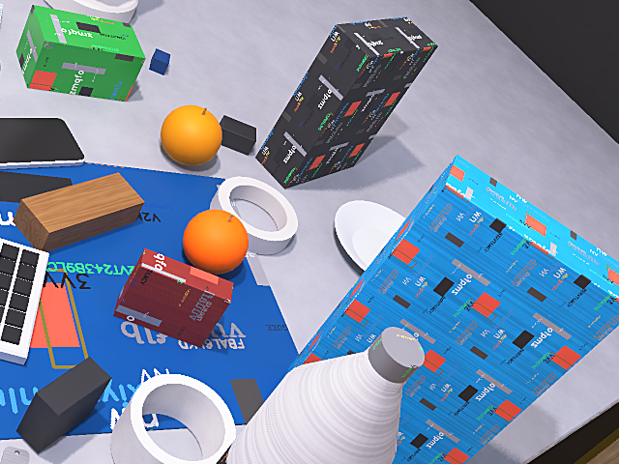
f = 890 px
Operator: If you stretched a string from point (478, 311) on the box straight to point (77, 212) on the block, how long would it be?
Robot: ~15.9 in
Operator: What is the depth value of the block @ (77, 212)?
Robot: Its depth is about 34.6 in.
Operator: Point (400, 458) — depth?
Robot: About 33.9 in from the camera.
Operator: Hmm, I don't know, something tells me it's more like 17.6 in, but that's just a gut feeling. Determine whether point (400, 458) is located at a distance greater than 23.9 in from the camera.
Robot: Yes.
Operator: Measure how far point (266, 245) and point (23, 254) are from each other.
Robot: approx 11.4 in
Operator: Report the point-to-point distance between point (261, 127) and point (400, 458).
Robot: My estimate is 21 in.
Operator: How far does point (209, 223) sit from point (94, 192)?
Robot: Approximately 4.8 in.
